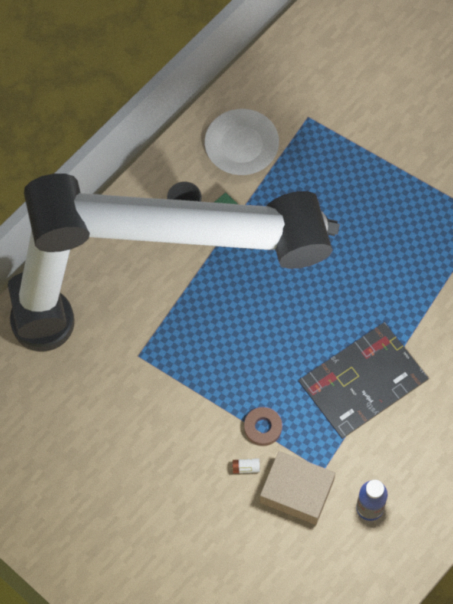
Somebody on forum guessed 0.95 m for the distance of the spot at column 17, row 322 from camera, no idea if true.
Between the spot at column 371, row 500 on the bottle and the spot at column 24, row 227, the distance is 0.84 m.
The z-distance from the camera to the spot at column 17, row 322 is 2.98 m.
